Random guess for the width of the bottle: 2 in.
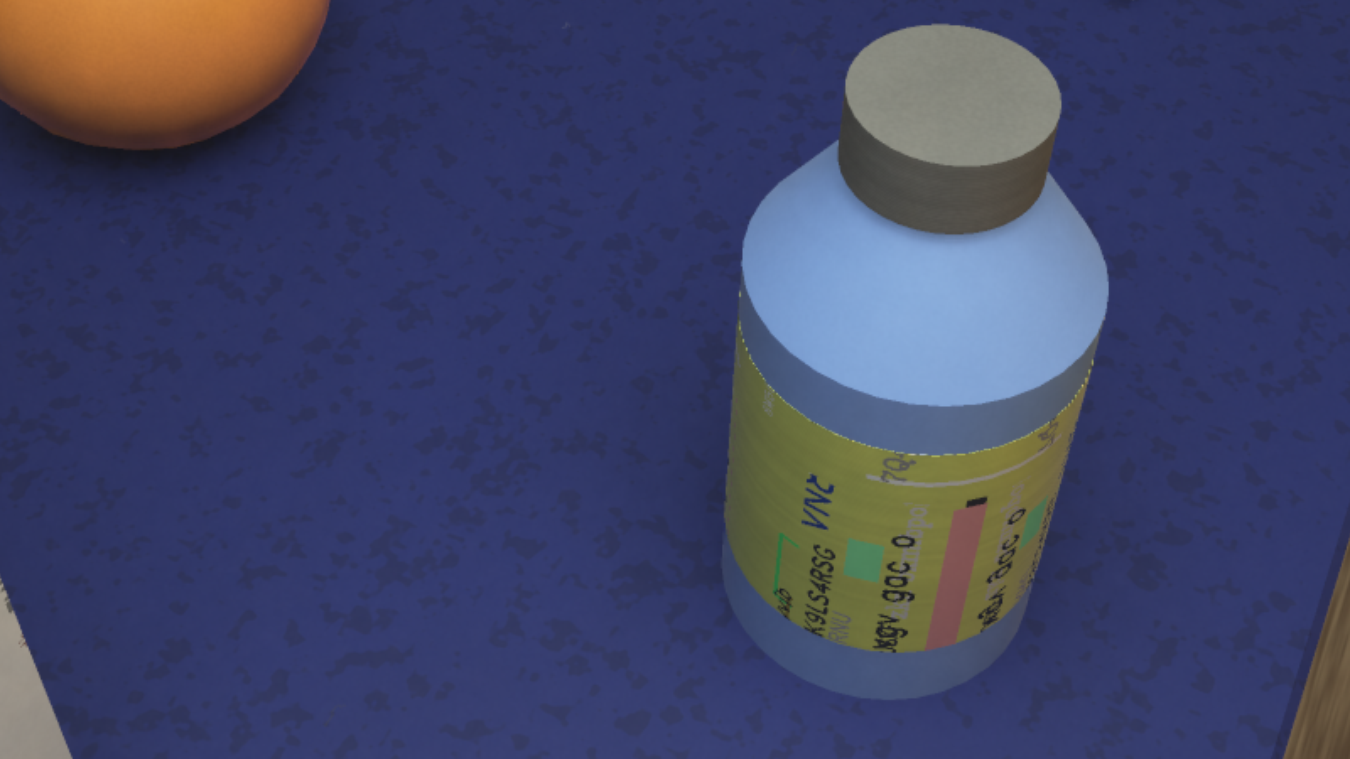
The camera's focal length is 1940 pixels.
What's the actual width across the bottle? 2.1 in
